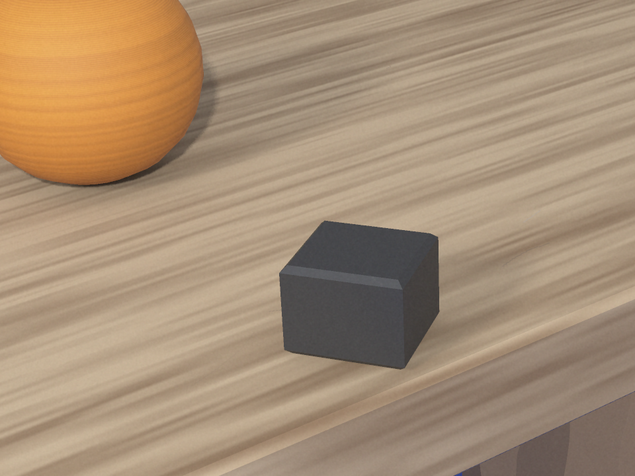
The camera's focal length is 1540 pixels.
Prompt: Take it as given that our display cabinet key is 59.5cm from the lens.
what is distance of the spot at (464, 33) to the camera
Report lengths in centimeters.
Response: 53.5

